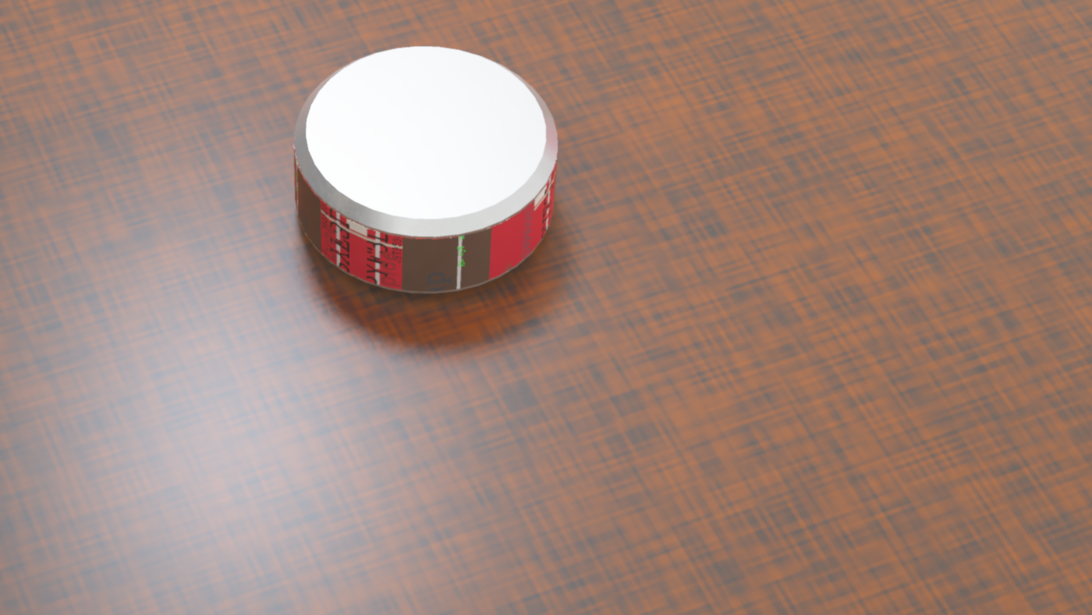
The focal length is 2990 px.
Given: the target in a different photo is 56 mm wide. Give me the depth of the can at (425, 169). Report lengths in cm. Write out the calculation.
True size ≈ 8.4 cm
Endpoints: (294, 170), (556, 170)
Size in the image = 556 − 294 = 262 px
Distance from the camera = focal length × true size / size in the image = 2990 × 8.4 / 262 = 95.9 cm
